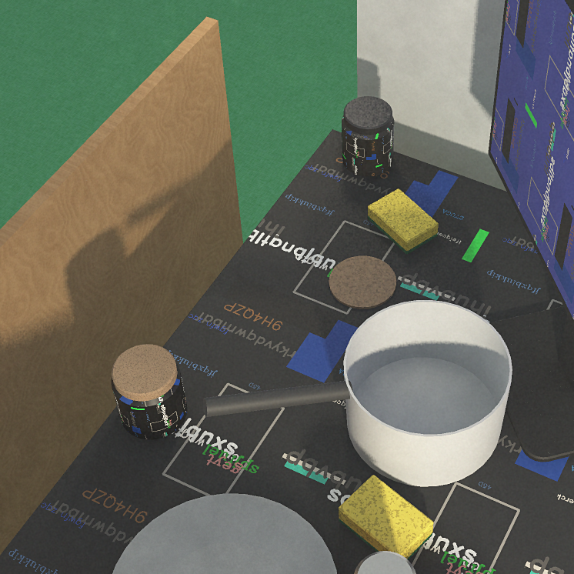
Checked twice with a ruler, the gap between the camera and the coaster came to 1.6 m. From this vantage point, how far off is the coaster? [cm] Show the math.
Distance from the camera ≈ 160.0 cm (given)
There's nothing to calculate: the depth is 160.0 cm.
